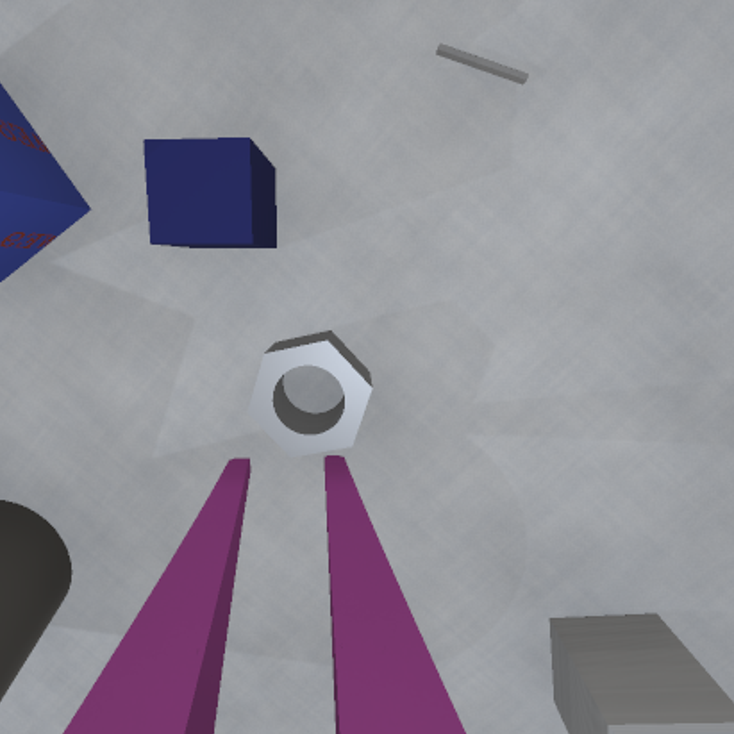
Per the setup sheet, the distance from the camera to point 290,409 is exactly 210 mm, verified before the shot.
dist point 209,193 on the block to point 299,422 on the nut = 116 mm.
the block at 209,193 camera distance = 142 mm.
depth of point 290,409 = 210 mm.
